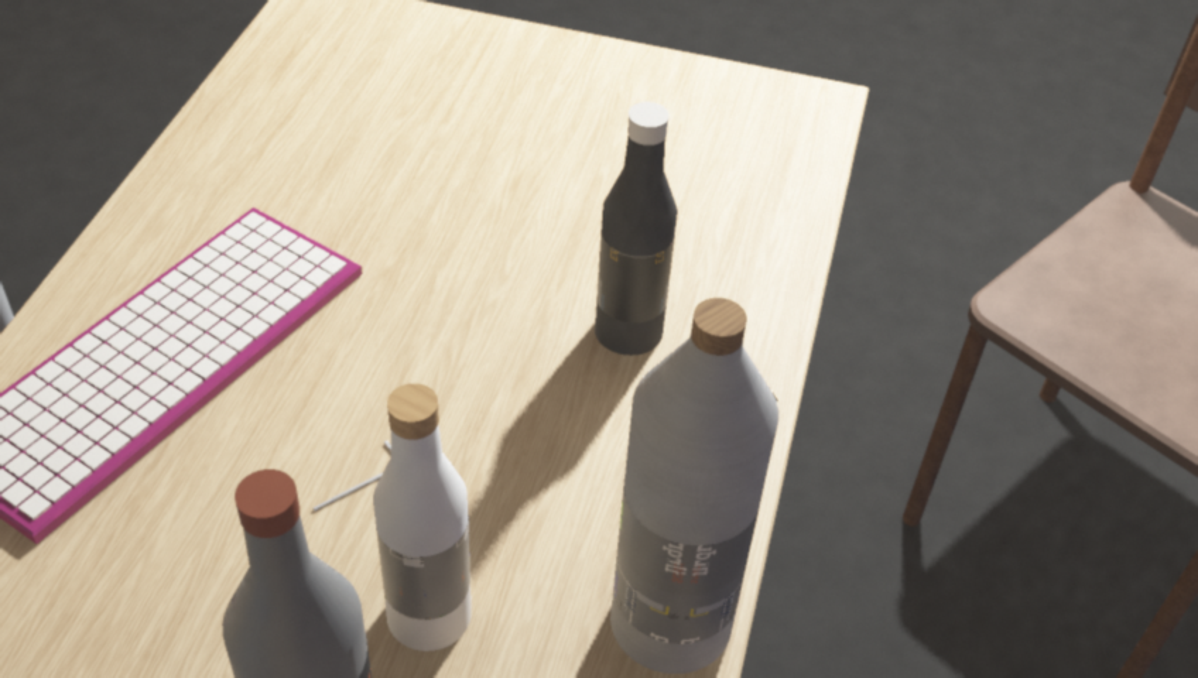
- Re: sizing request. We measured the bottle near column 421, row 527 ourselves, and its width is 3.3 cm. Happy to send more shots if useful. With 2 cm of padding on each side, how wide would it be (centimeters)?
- 7.3 cm
